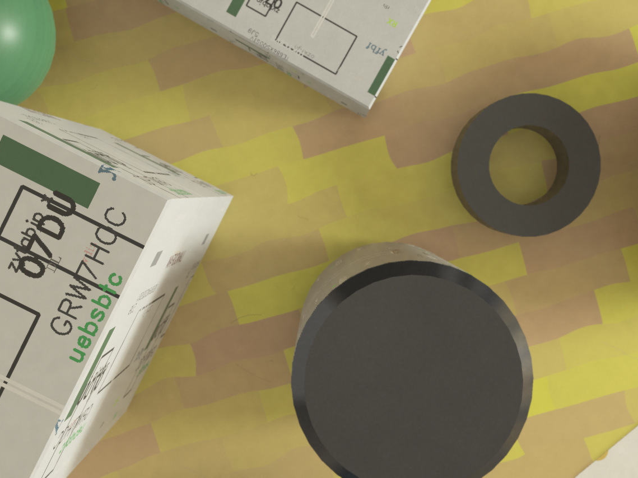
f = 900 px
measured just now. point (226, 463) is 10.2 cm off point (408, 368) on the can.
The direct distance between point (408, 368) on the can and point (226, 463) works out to 10.2 cm.
